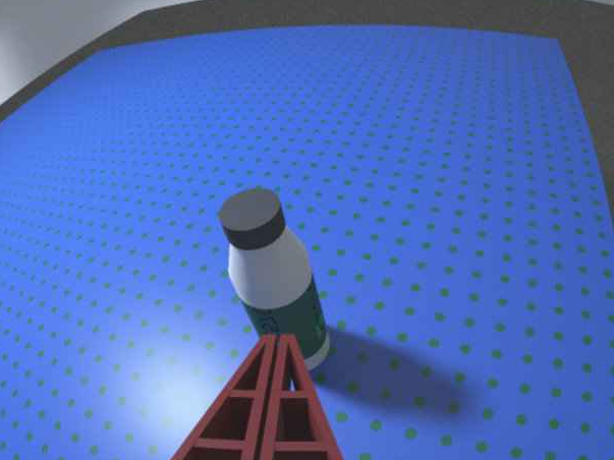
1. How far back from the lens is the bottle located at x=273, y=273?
Around 20.4 centimetres.
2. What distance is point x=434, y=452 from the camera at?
Looks like 21.3 centimetres.
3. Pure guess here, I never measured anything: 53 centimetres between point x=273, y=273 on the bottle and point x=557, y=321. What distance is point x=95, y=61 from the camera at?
Close to 94.9 centimetres.
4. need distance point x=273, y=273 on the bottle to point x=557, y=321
20.2 centimetres
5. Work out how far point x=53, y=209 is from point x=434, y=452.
49.3 centimetres
